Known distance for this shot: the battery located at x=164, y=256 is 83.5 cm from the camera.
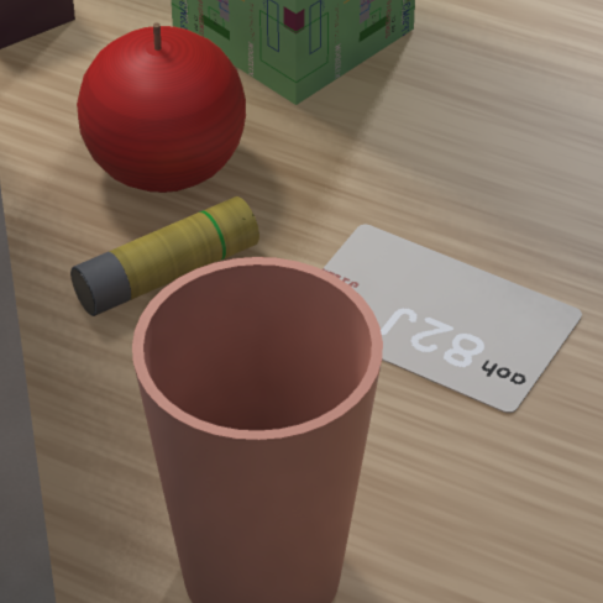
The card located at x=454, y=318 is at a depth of 83.6 cm.
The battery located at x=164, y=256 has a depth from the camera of 83.5 cm.
